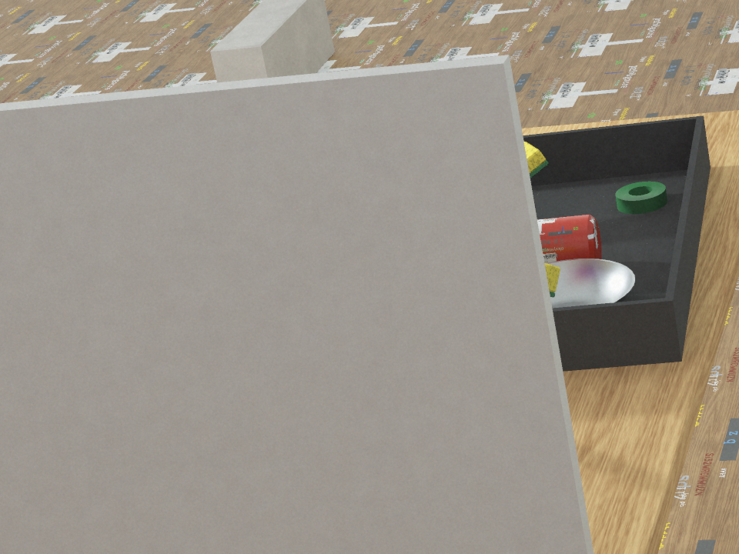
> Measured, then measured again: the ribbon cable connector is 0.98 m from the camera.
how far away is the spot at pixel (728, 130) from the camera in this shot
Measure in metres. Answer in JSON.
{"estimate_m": 3.04}
